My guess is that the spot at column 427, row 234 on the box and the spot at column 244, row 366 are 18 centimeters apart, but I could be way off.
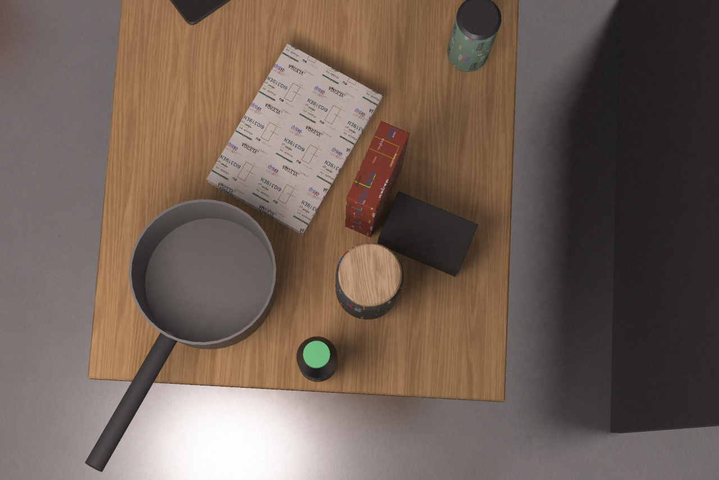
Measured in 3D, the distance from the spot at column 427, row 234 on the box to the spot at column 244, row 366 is 27 centimeters.
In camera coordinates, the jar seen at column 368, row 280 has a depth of 143 centimeters.
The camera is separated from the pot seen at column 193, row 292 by 155 centimeters.
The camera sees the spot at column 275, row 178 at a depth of 156 centimeters.
